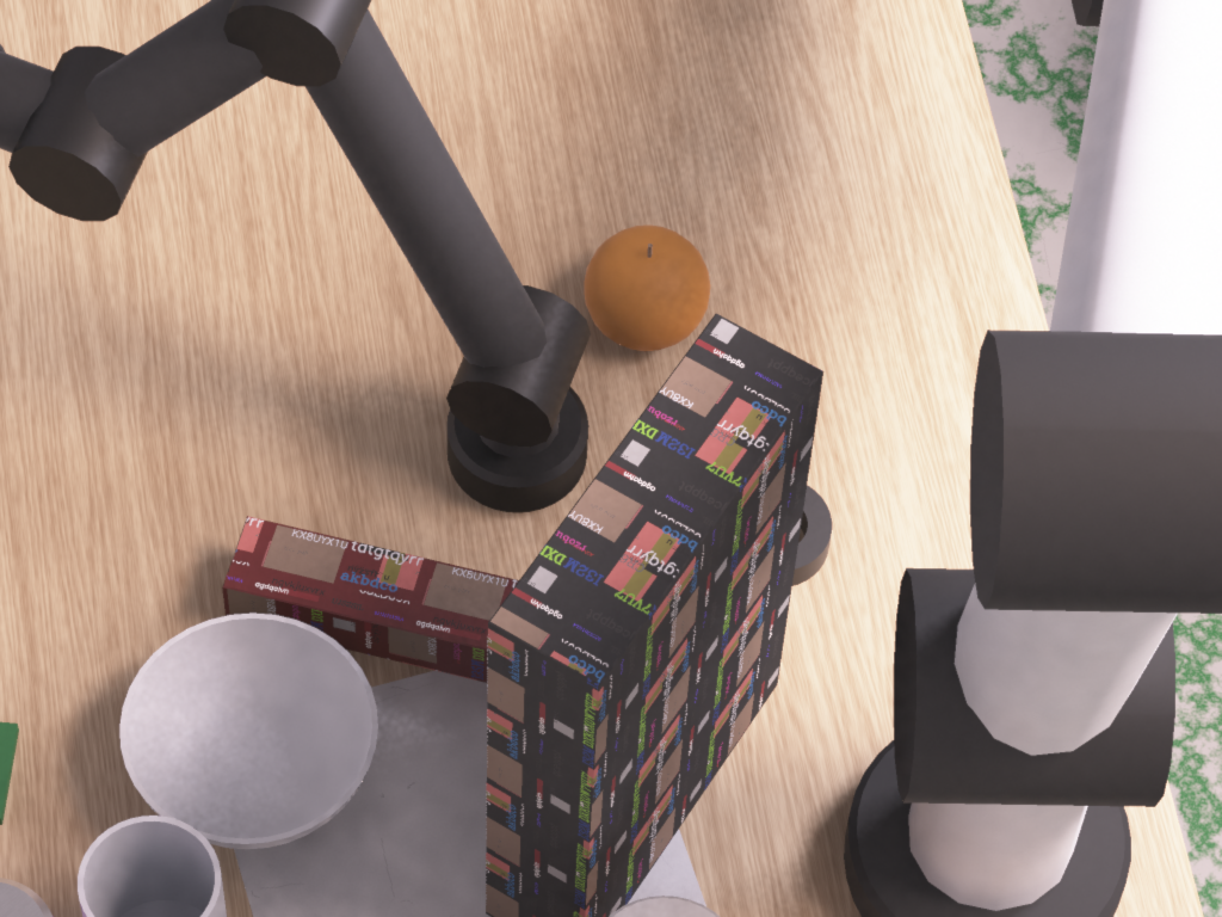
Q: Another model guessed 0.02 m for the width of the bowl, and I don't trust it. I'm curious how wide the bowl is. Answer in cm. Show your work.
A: Distance ≈ 197.9 cm
Edge pixels: (141, 669), (357, 787)
Size in the image = √((357 − 141)² + (787 − 669)²) = 246 px
Focal length ≈ 3890 px
Real size = distance × size in the image ÷ focal length = 197.9 × 246 ÷ 3890 = 12.5 cm
